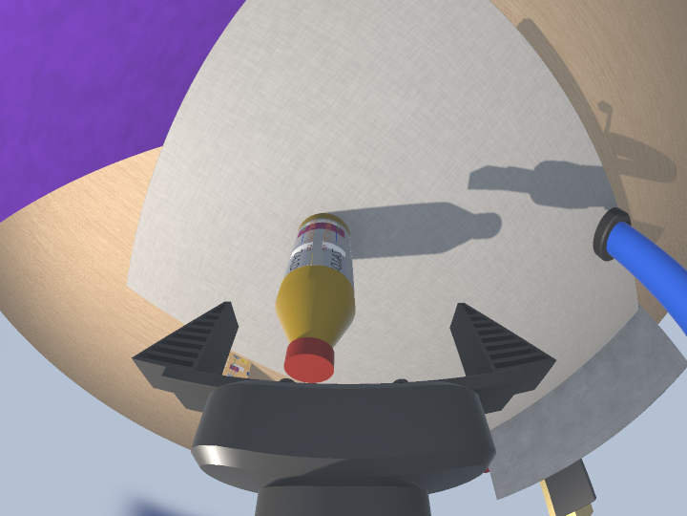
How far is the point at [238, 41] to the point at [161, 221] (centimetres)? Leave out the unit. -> 22.6
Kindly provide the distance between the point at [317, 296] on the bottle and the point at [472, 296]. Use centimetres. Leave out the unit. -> 26.3
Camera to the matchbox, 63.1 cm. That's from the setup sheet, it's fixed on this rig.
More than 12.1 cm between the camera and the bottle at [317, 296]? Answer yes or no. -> Yes.
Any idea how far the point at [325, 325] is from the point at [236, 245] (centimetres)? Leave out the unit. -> 18.8
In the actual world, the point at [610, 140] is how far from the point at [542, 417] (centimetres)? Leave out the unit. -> 149.5
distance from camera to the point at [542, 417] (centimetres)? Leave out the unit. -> 51.1
